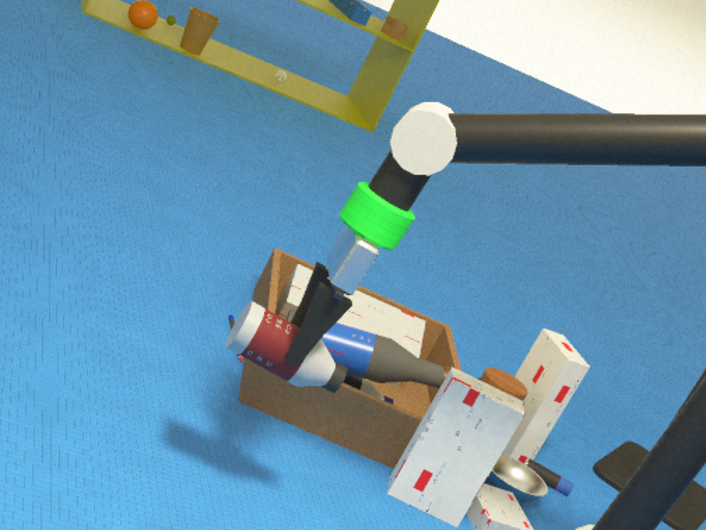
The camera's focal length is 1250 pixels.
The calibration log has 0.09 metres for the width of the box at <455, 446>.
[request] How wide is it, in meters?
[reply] 0.09 metres
